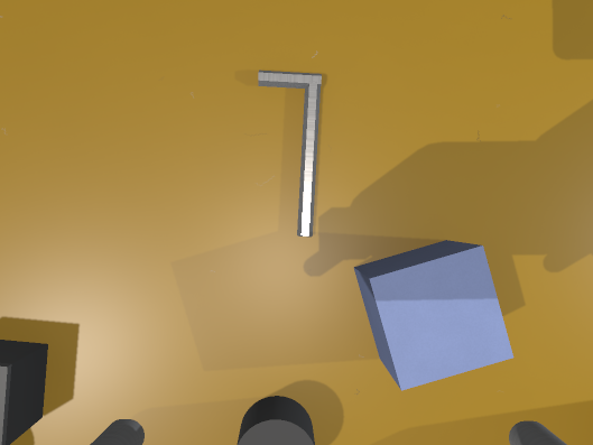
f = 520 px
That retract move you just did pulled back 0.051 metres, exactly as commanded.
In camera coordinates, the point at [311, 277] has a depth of 0.264 metres.
